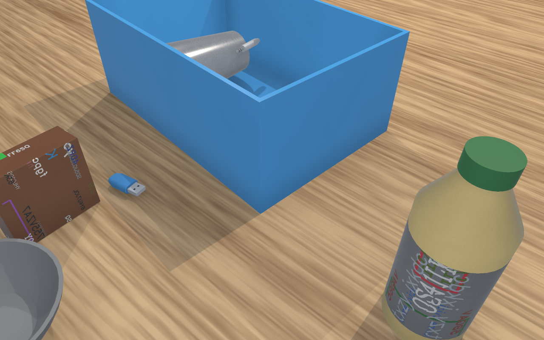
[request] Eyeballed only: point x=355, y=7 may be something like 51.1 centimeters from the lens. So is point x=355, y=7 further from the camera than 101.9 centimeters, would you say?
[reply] no
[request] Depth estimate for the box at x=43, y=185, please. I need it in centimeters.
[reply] 33.9 centimeters
